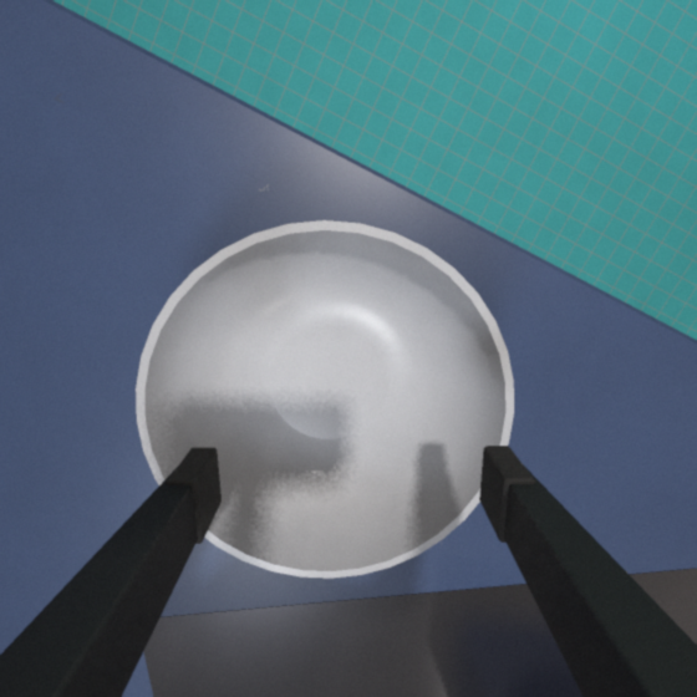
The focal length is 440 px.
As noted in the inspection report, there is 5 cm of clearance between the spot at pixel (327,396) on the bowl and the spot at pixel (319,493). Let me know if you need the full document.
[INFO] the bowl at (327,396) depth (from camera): 22 cm
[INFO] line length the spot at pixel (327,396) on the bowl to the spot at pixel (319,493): 5 cm
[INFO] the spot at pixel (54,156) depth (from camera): 20 cm
